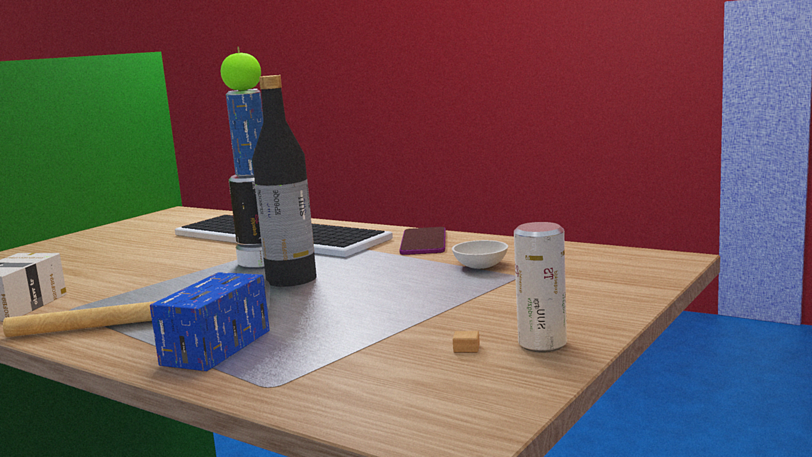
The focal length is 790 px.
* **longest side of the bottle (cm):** 30.1
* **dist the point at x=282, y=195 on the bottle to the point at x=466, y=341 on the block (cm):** 39.4
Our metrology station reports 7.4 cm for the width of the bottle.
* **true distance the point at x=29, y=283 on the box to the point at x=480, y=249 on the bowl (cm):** 65.7
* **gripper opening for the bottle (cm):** 7.4
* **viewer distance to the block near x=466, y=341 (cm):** 86.1
